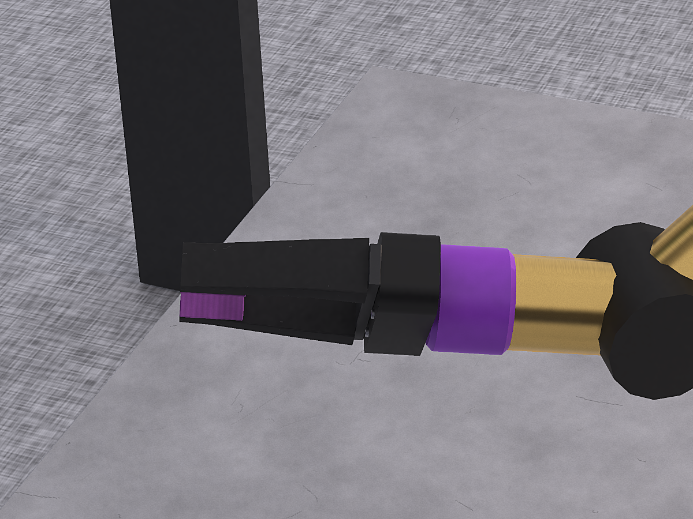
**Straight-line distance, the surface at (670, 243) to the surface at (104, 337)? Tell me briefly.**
About 160.4 cm.

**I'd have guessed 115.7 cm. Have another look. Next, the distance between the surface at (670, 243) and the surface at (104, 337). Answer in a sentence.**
The distance is about 160.4 cm.

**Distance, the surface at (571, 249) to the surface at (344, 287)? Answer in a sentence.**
They're about 52.9 cm apart.

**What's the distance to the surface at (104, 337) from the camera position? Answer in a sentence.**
Its depth is about 275.3 cm.

